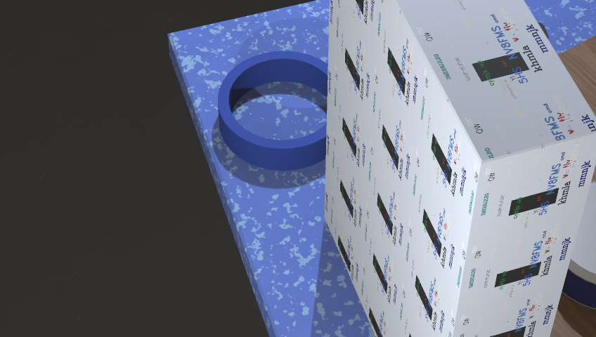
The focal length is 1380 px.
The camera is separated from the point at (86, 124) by 216.3 cm.
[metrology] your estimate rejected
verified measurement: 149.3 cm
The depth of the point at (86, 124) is 149.3 cm.
